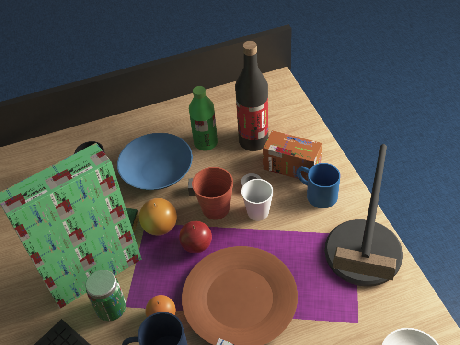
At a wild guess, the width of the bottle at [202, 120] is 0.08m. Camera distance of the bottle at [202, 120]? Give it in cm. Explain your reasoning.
Physical size ≈ 5.9 cm
Opposite edges: (190, 119), (214, 117)
Size in pixels = sqrt((214 - 190)^2 + (119 - 117)^2) = 24 px
Focal length ≈ 610 px
Distance = focal length * physical size / size in pixels = 610 * 5.9 / 24 = 150.0 cm
